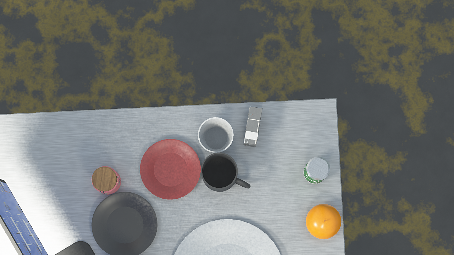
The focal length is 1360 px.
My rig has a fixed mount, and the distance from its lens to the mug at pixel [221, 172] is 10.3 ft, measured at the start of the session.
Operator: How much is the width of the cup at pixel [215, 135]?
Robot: 0.3 ft
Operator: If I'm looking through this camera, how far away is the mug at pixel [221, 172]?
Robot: 10.3 ft
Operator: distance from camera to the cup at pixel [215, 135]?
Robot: 10.3 ft
